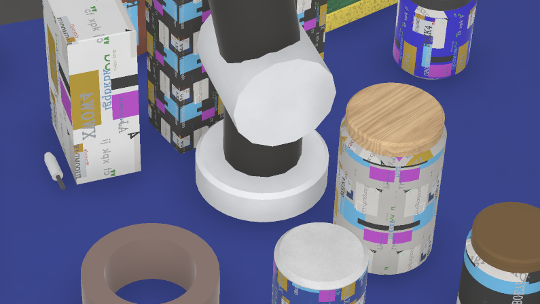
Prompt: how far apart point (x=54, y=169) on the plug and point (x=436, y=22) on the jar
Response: Just about 1.3 feet.

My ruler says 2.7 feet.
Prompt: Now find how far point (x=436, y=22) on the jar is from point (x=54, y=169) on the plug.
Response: I get 2.7 feet.

